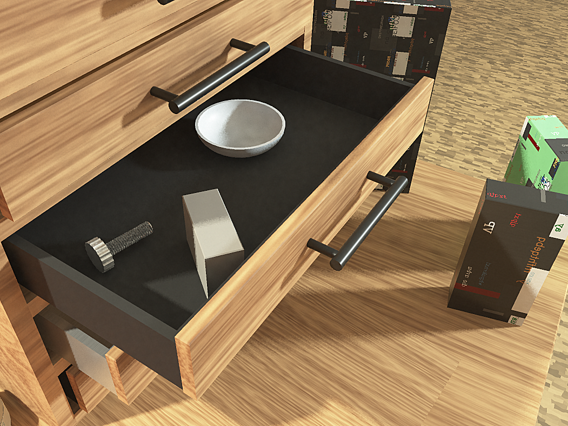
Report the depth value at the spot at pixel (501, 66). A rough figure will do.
It's about 285 centimeters away.

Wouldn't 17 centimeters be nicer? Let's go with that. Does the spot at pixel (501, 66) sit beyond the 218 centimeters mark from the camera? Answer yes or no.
yes

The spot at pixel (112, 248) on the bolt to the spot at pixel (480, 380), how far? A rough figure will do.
Close to 42 centimeters.

